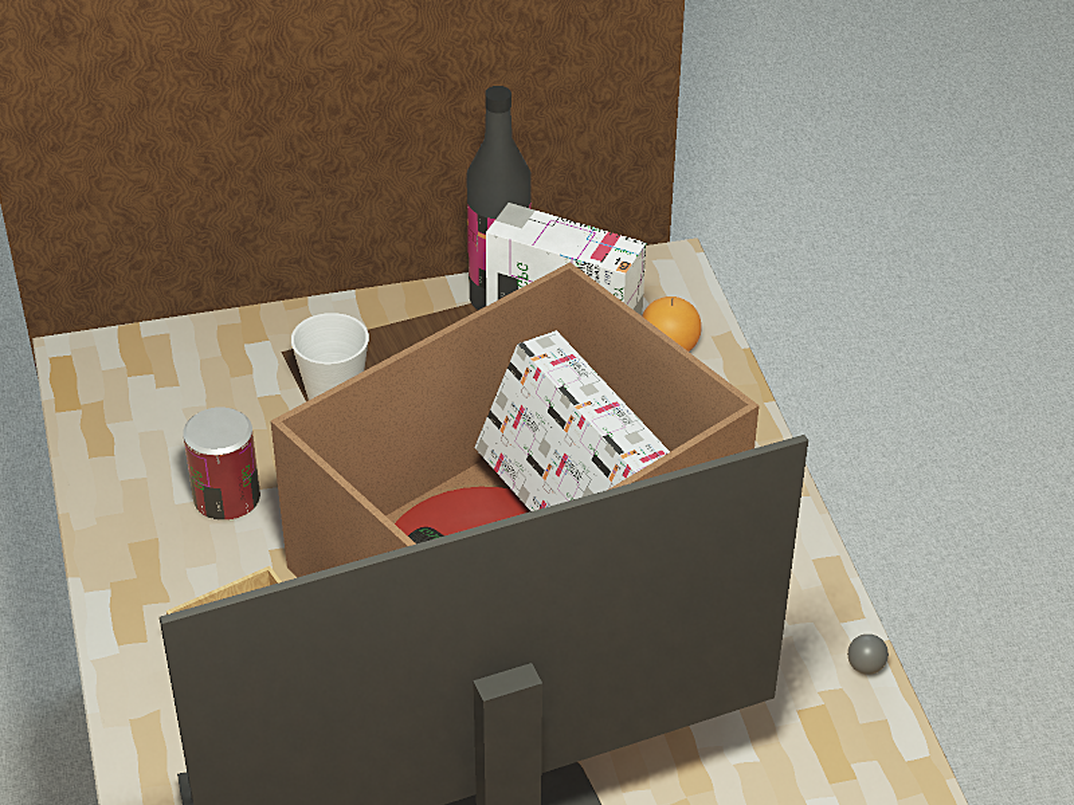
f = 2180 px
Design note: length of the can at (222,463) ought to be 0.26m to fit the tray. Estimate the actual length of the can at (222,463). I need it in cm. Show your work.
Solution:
Depth: about 238.3 cm
Endpoints: (214, 407), (228, 519)
Size in pixels = sqrt((228 - 214)^2 + (519 - 407)^2) = 113 px
Real size = depth * size in pixels / focal length = 238.3 * 113 / 2180 = 12.4 cm
